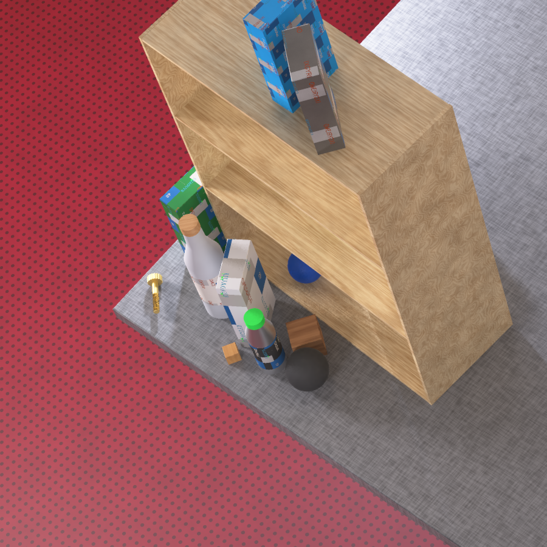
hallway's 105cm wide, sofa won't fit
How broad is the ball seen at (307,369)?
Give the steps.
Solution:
Depth: about 390.2 cm
Edge pixels: (285, 369), (329, 369)
Apparent size = 329 - 285 = 44 px
Focal length: about 2600 px
True size = depth * apparent size / focal length = 390.2 * 44 / 2600 = 6.6 cm
